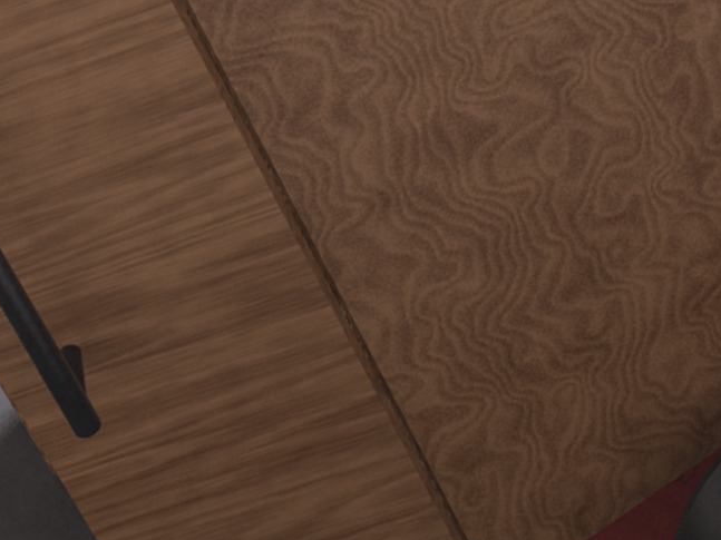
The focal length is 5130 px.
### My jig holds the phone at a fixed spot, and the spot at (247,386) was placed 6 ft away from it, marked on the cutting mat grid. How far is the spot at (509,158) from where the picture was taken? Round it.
6 ft.

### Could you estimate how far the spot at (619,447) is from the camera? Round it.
6 ft.

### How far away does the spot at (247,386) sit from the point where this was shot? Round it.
6 ft.

